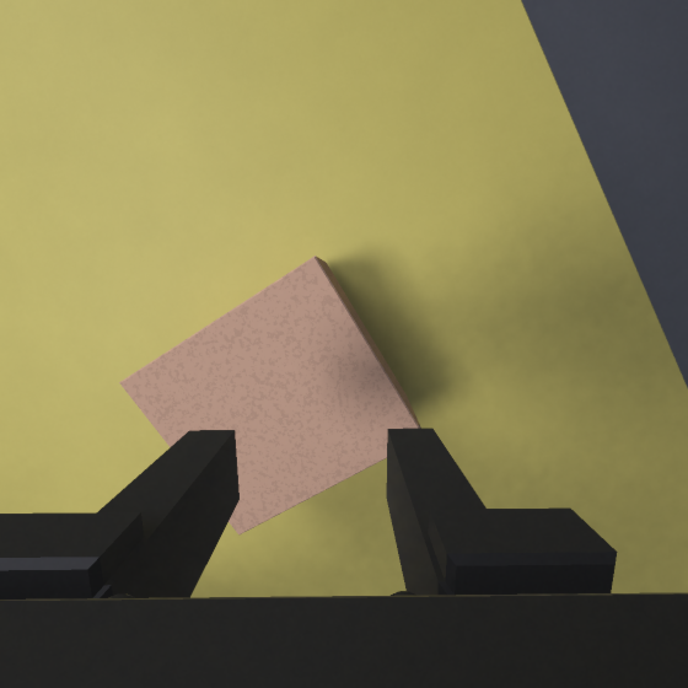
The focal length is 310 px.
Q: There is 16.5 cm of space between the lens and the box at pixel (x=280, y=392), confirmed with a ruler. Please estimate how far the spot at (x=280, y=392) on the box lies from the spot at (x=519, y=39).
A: 25 cm
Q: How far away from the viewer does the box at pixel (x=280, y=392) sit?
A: 16.5 cm
